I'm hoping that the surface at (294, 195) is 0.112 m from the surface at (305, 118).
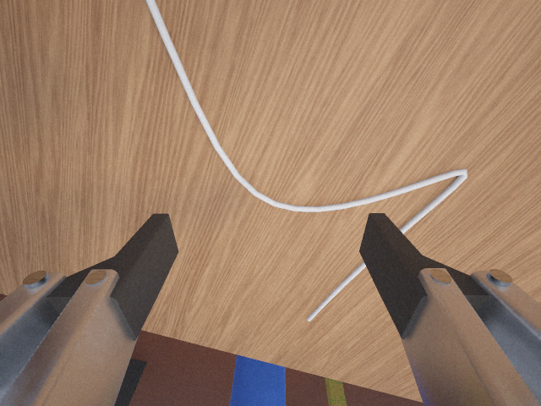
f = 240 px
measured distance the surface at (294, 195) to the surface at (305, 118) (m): 0.055
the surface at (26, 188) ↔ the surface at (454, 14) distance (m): 0.297
